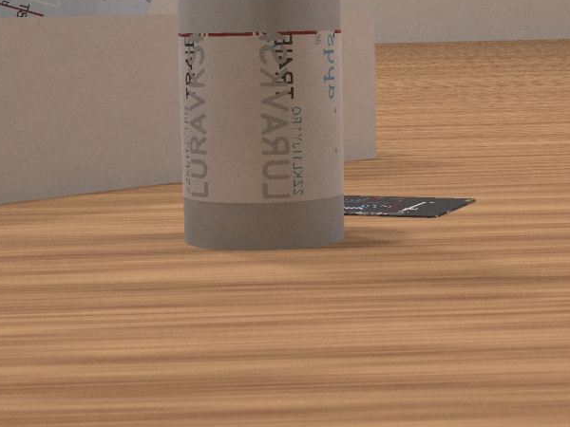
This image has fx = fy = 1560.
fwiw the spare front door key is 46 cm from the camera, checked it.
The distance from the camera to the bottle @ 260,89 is 48 cm.
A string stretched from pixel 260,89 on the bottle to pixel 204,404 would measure 20 cm.
